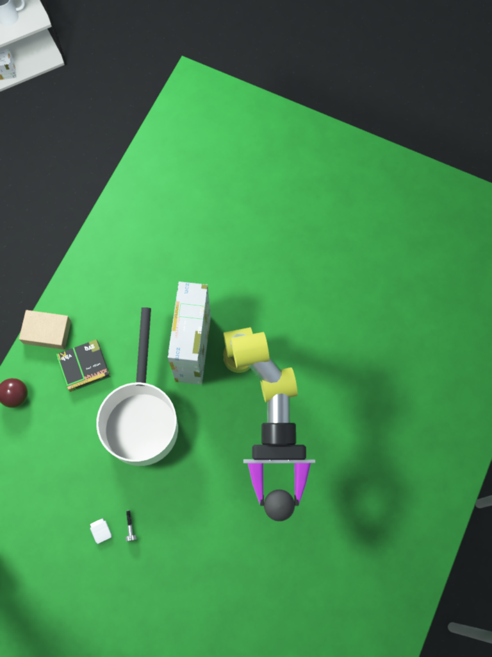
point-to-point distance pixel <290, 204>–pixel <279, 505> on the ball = 2.7ft
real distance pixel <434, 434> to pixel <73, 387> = 2.7ft
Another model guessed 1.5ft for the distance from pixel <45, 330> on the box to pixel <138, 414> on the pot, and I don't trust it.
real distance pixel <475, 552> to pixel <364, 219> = 3.8ft
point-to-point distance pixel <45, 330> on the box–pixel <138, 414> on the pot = 1ft
